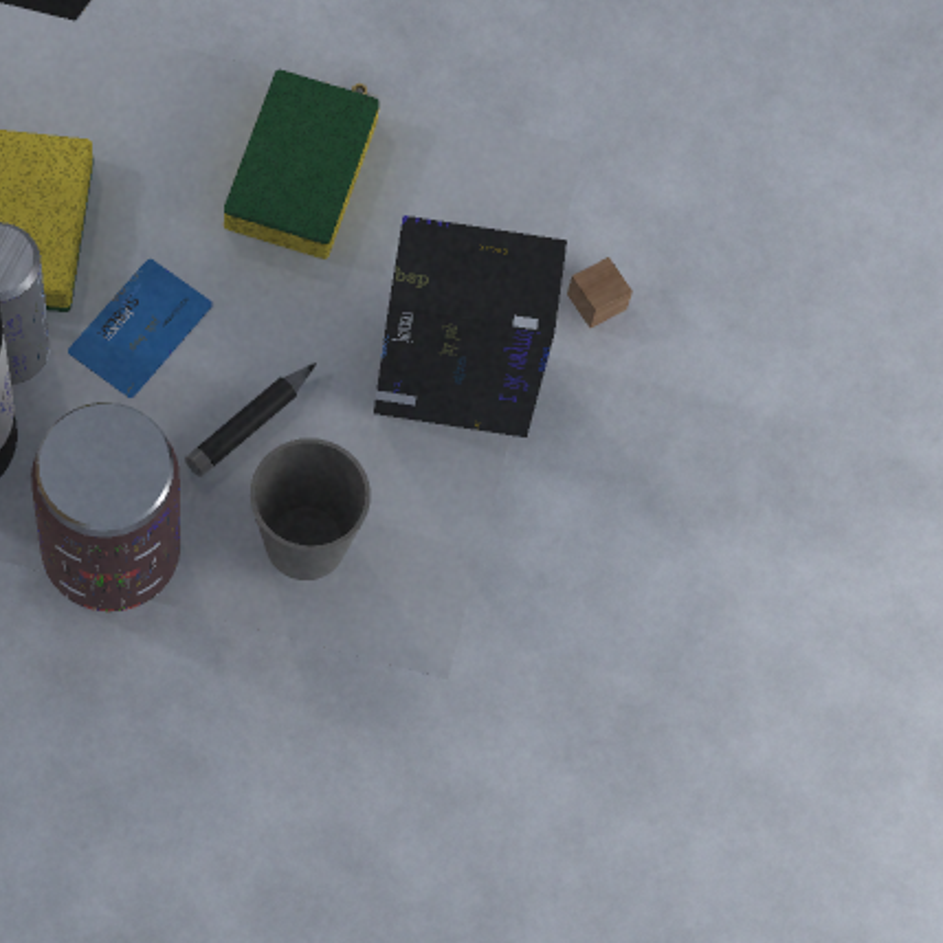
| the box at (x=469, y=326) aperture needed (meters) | 0.1 |
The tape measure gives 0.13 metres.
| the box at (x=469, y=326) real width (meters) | 0.13 |
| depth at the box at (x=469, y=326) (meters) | 2.31 |
